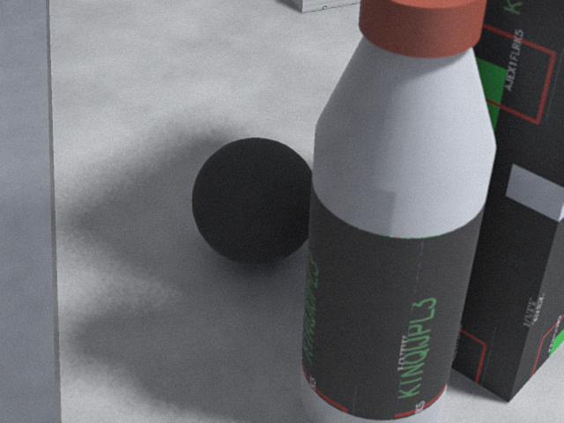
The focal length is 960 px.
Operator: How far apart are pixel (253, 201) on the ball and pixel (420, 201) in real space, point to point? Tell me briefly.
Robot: ~10.7 centimetres
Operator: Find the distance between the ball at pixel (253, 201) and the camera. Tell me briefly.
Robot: 33.9 centimetres or so.
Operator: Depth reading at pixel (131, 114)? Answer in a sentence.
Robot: Pixel (131, 114) sits about 44.9 centimetres away.
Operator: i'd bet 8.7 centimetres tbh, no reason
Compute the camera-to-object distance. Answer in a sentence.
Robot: It's roughly 44.9 centimetres from the lens.
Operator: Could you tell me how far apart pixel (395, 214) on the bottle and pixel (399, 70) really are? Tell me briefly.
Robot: Roughly 3.7 centimetres in a straight line.
